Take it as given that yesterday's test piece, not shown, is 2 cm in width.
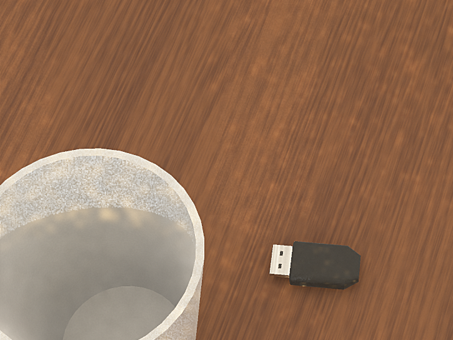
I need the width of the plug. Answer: 1.9 cm.
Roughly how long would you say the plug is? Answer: 3.9 cm.
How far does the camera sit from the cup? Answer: 45 cm.
